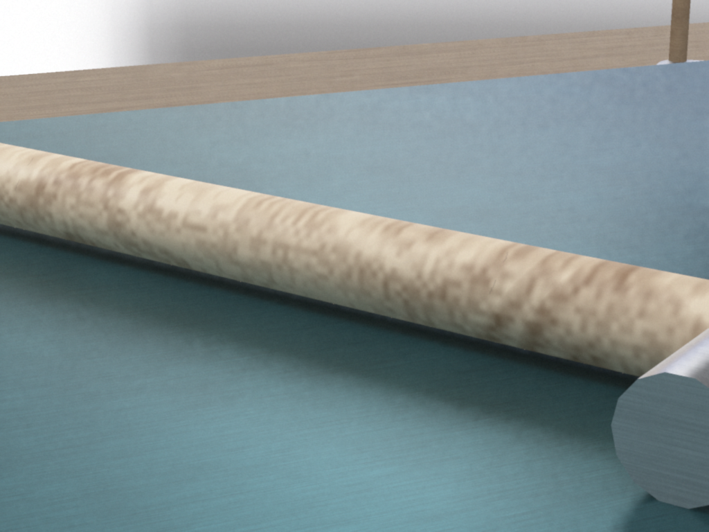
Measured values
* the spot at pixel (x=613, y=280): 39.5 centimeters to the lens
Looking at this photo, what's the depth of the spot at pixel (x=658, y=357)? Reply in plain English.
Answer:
38.4 centimeters.
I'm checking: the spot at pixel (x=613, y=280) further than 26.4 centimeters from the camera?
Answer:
yes
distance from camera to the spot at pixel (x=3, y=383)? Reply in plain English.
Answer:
40.3 centimeters.
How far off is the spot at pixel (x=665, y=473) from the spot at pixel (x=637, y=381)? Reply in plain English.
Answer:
2.2 centimeters
